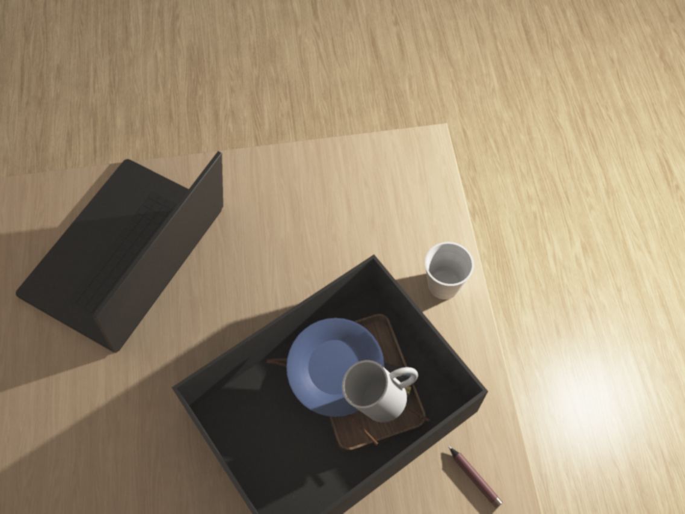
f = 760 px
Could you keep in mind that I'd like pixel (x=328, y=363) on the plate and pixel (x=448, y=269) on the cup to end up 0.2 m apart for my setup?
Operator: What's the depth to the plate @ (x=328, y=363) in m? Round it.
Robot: The depth is 1.3 m.
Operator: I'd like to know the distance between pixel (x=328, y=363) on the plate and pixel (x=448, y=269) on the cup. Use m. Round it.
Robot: ~0.3 m
